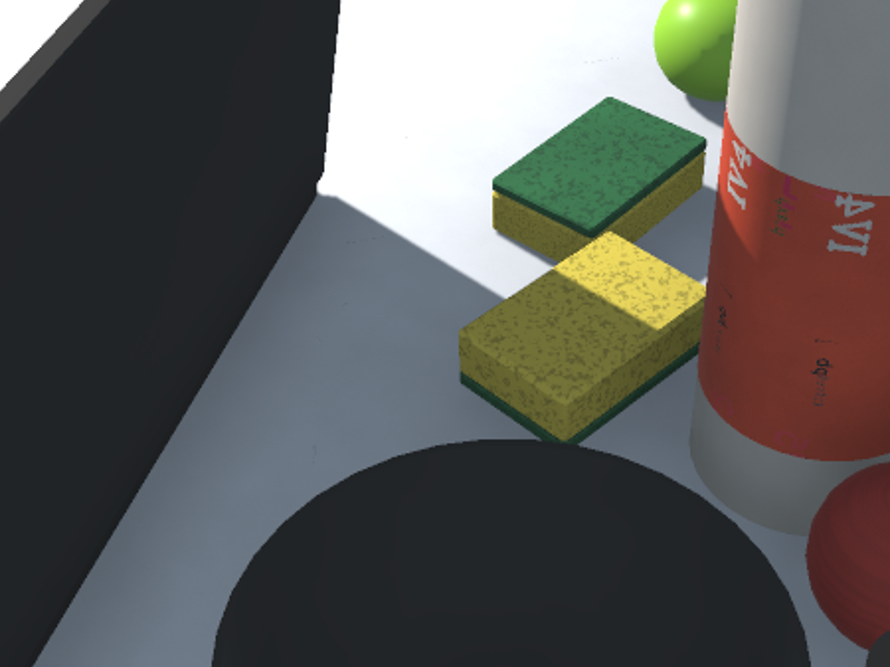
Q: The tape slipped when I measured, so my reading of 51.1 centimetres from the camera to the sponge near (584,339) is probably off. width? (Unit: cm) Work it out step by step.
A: Depth ≈ 63.6 cm
Edge pixels: (539, 277), (632, 400)
Size in the image = √((632 − 539)² + (400 − 277)²) = 154 px
Focal length ≈ 1590 px
Real size = depth × size in the image / focal length = 63.6 × 154 / 1590 = 6.2 cm
